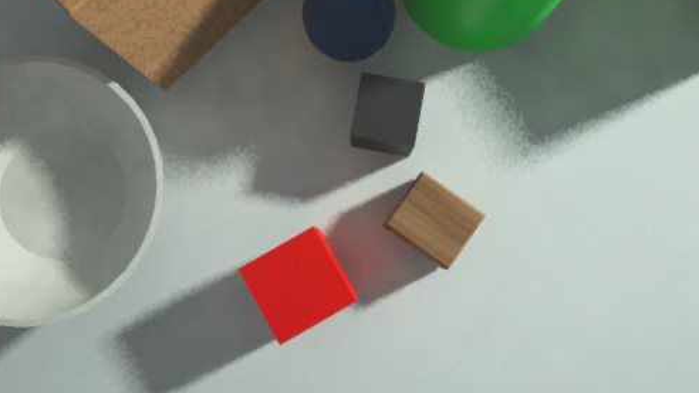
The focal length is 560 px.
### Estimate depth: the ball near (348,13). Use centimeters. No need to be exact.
About 23cm.

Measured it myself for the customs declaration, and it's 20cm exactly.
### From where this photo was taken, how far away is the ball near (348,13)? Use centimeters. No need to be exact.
20cm from the camera.

